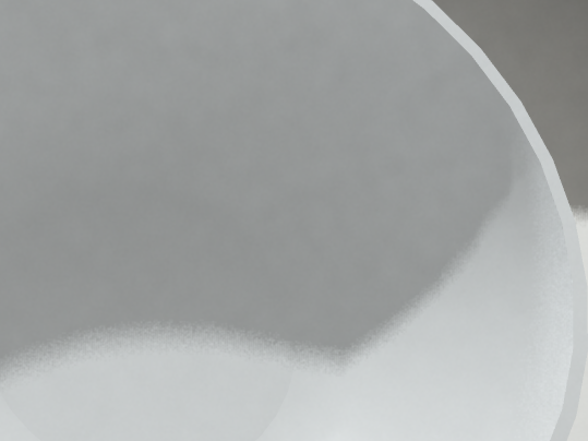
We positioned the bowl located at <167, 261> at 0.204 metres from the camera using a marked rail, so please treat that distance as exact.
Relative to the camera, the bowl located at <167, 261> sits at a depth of 0.204 metres.
